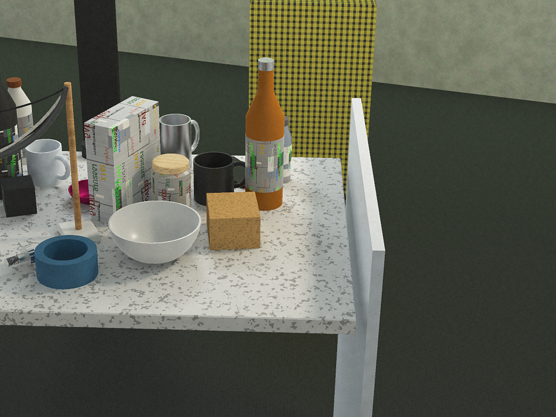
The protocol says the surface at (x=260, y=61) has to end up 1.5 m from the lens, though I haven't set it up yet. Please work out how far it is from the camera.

1.93 m

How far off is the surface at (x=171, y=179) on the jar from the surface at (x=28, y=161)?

0.35 m

